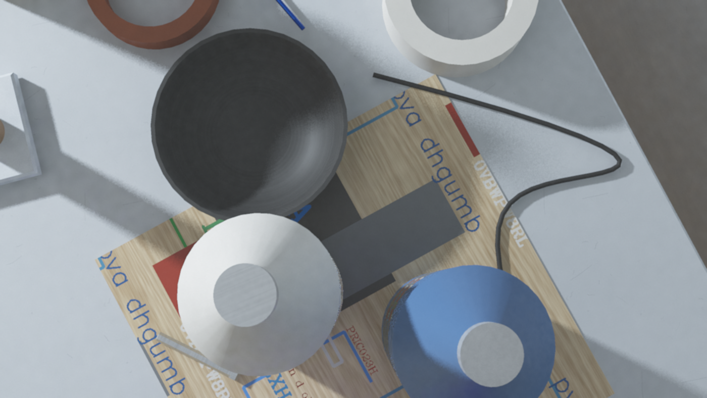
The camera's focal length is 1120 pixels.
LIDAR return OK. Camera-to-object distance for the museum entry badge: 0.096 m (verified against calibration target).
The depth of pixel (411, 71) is 0.855 m.
